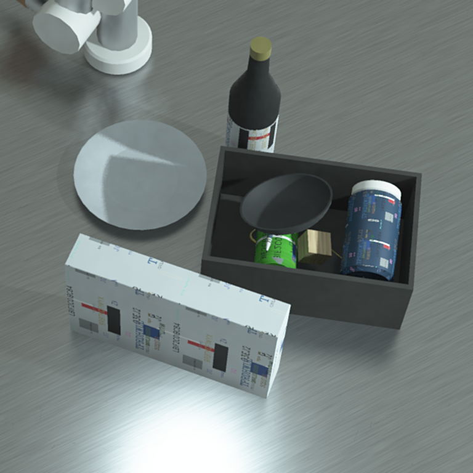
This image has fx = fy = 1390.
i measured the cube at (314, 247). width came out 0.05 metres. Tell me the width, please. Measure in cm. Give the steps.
Real span ≈ 5.0 cm (as stated)
Answer: 5.0 cm
